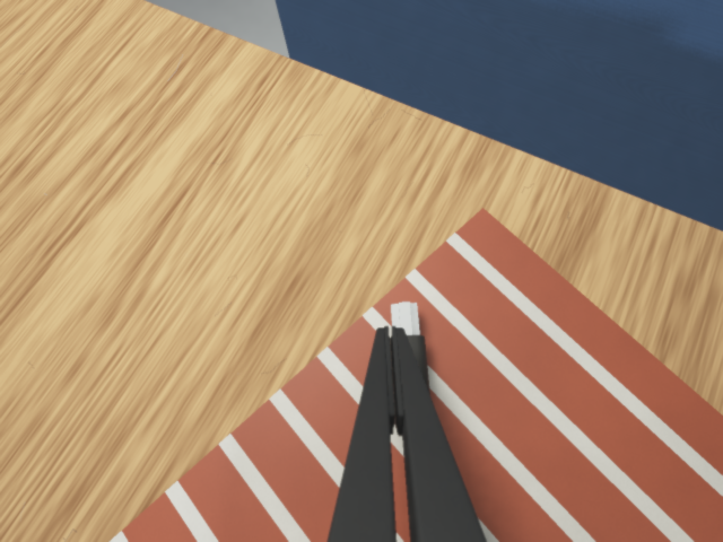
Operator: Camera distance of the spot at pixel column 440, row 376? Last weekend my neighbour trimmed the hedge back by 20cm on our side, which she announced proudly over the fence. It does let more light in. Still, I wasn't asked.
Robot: The spot at pixel column 440, row 376 sits about 19.4cm away.
